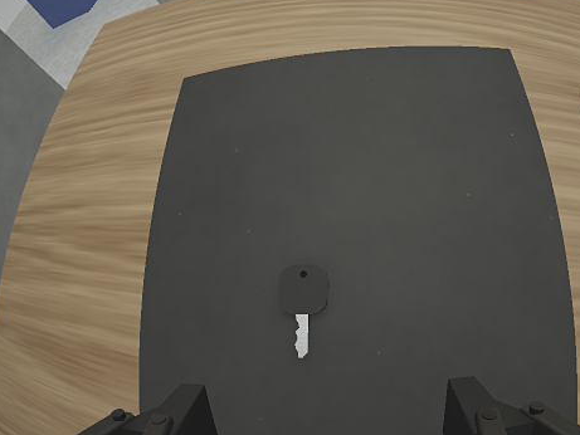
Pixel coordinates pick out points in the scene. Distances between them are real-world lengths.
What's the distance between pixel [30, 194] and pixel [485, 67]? 41.8cm.
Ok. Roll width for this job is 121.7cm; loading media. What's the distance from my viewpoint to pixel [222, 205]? 23.2cm.
